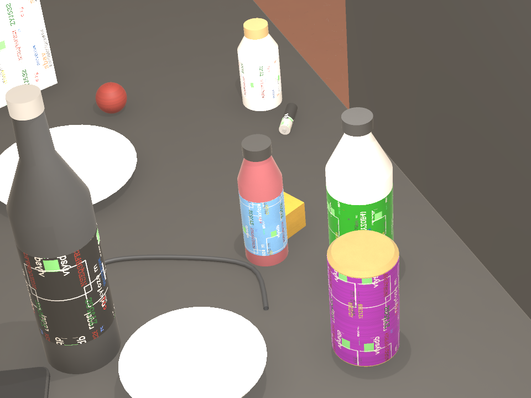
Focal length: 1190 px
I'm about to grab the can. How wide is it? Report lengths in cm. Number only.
6.4

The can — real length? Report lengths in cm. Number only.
13.2

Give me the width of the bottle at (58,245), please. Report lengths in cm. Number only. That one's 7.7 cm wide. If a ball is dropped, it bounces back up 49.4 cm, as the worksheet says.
7.7

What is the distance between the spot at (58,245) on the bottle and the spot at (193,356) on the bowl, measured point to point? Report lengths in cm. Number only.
19.5

